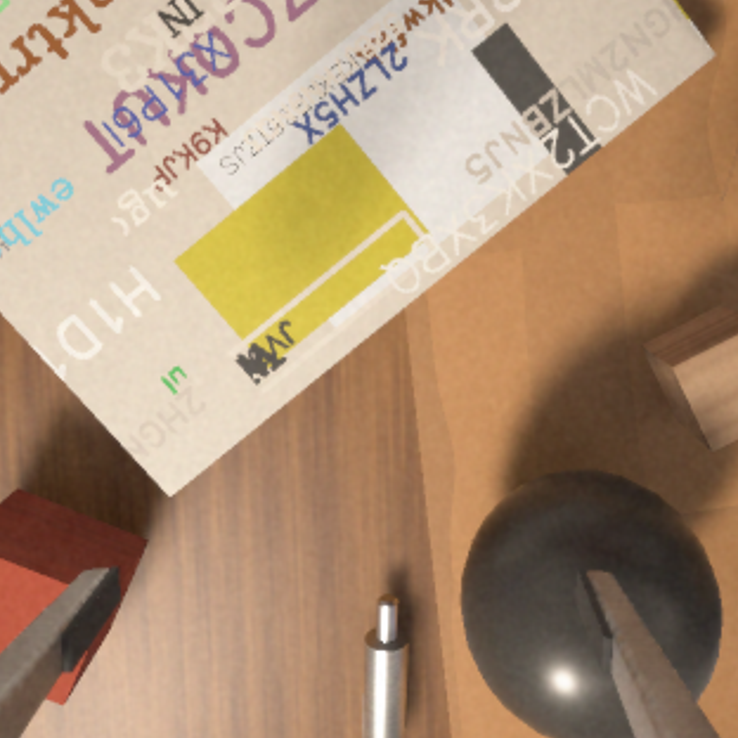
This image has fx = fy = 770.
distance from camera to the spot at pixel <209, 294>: 18.1 centimetres
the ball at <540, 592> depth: 15.6 centimetres
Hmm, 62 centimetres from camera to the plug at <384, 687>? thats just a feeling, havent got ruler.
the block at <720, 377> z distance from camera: 17 centimetres
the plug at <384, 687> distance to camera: 20.7 centimetres
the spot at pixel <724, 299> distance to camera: 18.8 centimetres
